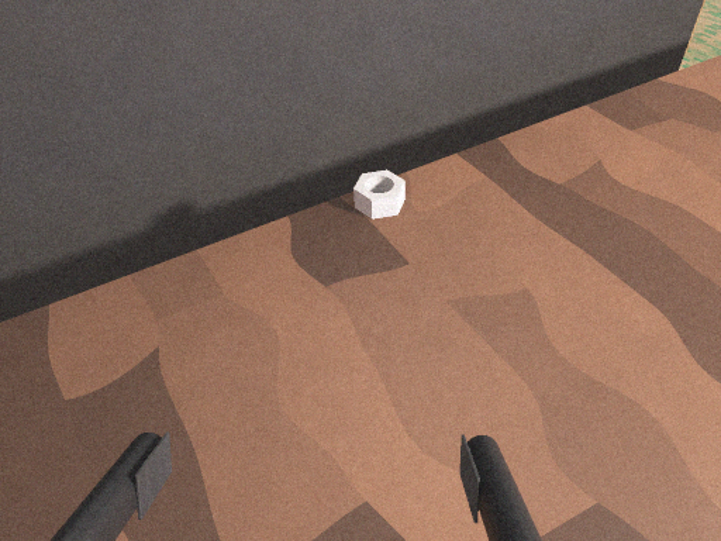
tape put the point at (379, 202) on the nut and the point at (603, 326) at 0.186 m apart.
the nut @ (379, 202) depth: 0.446 m
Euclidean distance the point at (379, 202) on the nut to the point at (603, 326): 0.186 m
